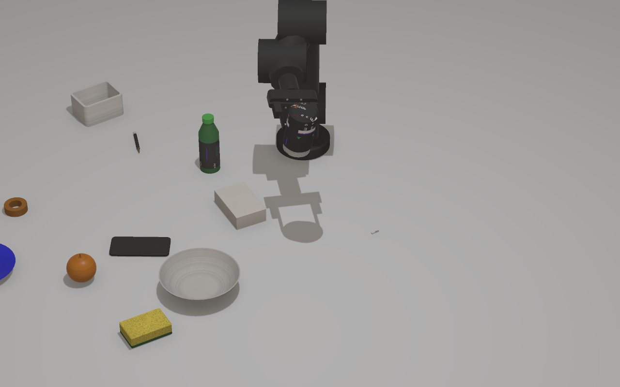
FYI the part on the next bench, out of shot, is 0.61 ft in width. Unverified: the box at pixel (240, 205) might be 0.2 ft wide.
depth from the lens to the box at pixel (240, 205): 12.5 ft
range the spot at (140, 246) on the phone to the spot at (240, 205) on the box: 0.9 ft
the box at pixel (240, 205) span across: 0.3 ft
